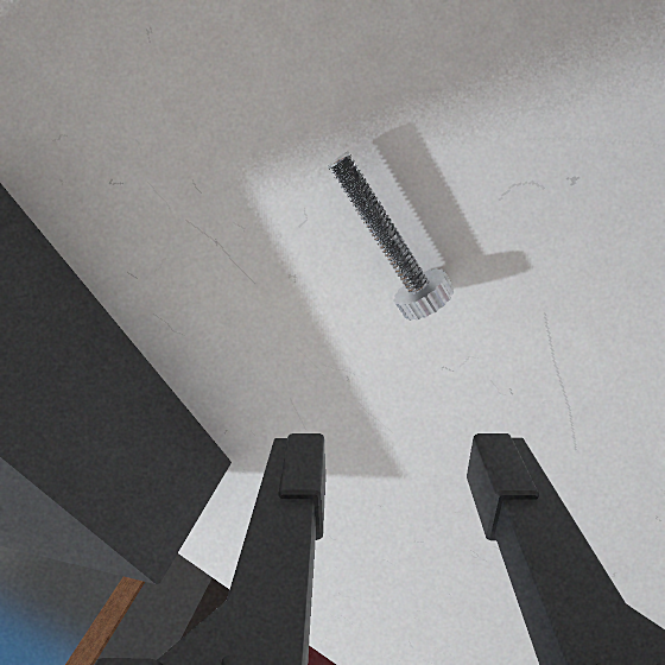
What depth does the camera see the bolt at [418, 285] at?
Approx. 106 mm
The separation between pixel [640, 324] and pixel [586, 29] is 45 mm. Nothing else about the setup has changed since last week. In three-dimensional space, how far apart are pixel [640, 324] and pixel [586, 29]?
45 mm
